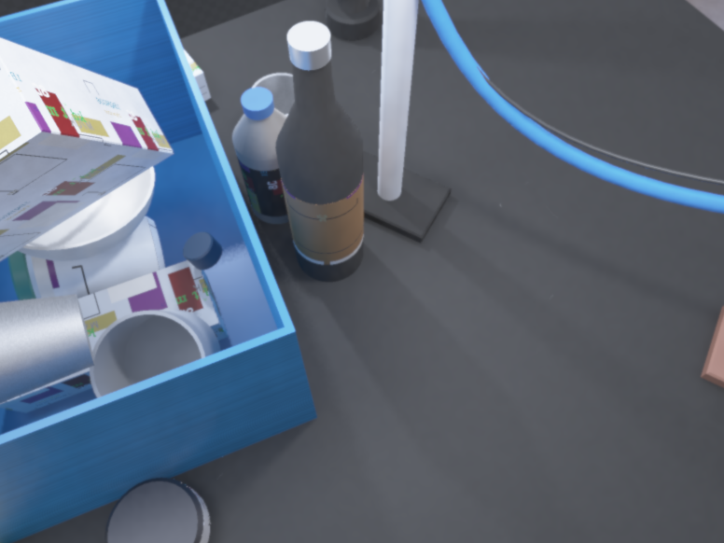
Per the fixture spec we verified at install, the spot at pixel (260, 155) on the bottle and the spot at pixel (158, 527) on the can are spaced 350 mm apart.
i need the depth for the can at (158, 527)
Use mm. 513
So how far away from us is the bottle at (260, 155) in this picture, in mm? 595
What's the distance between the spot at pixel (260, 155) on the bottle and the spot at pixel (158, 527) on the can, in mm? 350
